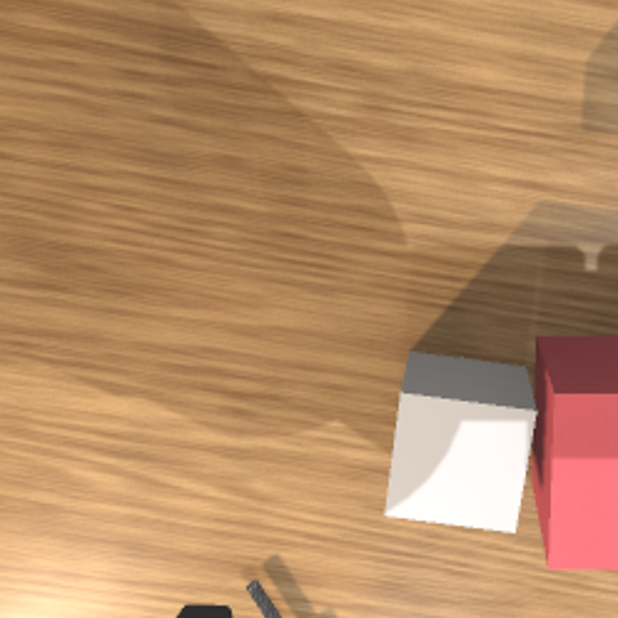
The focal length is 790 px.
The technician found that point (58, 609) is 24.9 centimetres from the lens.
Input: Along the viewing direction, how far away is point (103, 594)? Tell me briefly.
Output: The depth is 24.5 centimetres.
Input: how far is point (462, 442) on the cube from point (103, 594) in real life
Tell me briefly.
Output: It comes to 12.5 centimetres.
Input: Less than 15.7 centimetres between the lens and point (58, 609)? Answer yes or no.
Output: no
